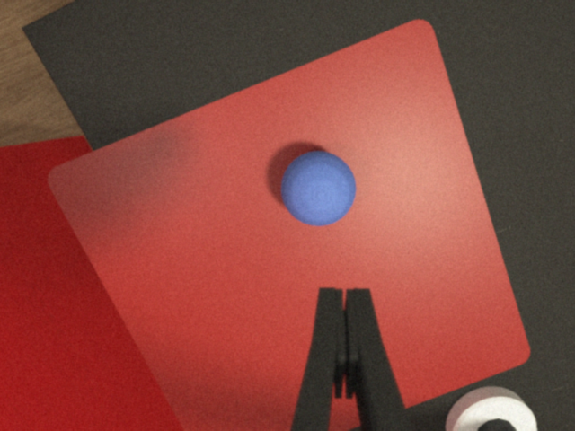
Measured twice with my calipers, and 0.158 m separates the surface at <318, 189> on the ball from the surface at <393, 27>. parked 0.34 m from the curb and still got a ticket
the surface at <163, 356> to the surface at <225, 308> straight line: 0.079 m
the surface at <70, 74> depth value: 0.389 m
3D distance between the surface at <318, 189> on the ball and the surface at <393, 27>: 0.158 m
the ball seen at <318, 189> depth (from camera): 0.349 m
